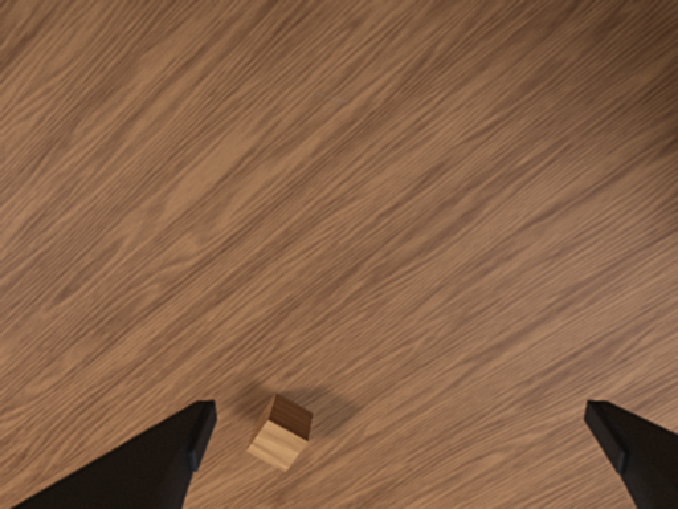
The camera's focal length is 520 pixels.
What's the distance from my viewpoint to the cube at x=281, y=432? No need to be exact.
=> The camera is 35 cm from the cube at x=281, y=432.
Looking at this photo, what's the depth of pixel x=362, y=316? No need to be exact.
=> Maybe 35 cm.
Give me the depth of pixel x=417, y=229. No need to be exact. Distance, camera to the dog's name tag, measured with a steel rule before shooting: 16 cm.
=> I'd estimate 33 cm.
